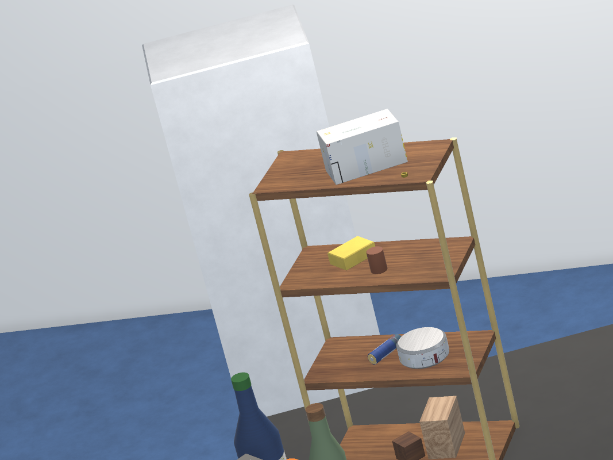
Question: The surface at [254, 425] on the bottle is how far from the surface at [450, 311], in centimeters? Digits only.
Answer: 246

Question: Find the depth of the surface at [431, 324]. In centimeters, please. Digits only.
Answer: 646

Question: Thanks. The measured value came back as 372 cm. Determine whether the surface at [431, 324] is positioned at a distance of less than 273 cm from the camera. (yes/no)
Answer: No.

